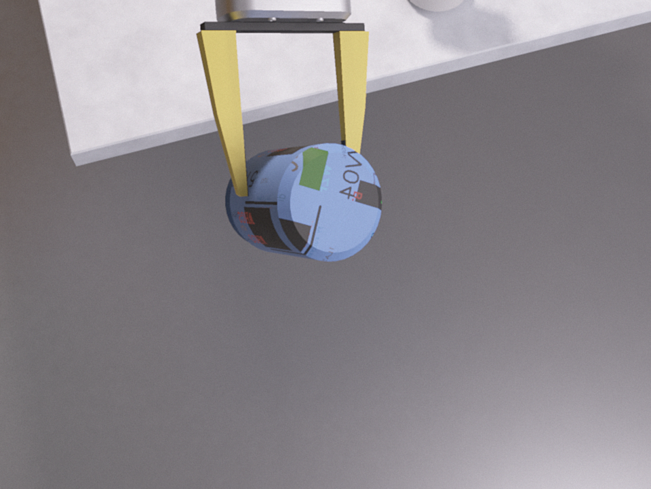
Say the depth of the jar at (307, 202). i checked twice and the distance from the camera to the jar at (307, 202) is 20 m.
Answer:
It looks closer to 20.1in, so I'd double-check that 20 m.
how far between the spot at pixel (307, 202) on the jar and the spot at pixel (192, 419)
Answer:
About 52.1in, straight-line.
